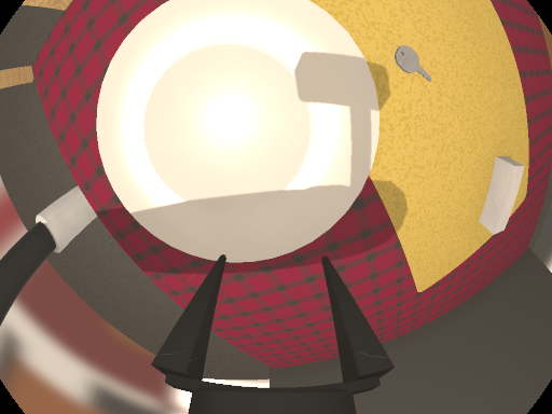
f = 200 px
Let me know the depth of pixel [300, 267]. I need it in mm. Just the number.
237
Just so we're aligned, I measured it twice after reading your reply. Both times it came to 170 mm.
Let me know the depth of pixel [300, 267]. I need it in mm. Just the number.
170
